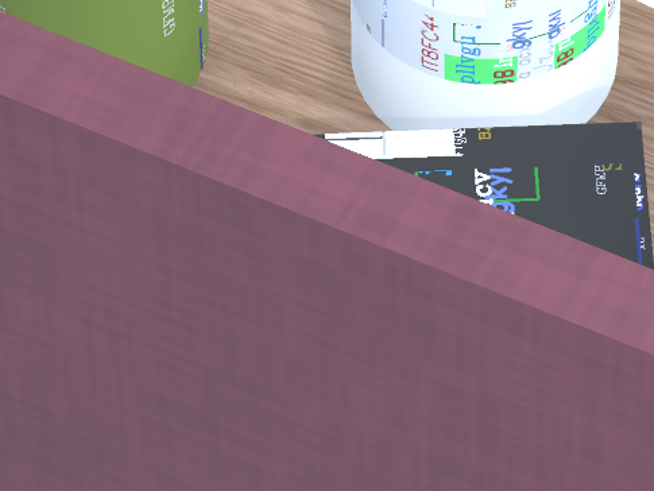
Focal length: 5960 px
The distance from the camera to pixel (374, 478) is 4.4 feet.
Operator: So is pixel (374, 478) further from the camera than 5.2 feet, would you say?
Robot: nope
